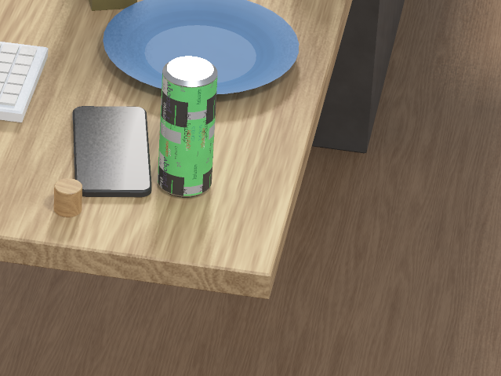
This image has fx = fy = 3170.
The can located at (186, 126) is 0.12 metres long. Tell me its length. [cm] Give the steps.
Physical span = 12.0 cm (your figure)
No estimate is needed, so the answer is 12.0 cm.
